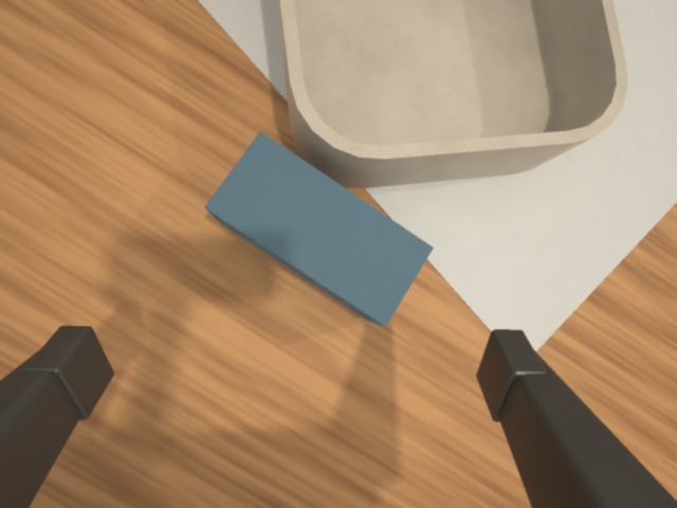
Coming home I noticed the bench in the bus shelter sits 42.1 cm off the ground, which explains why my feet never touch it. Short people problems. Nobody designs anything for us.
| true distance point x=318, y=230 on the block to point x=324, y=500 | 12.3 cm |
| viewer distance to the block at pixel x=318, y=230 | 14.7 cm |
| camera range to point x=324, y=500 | 17 cm |
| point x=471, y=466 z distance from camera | 17.9 cm |
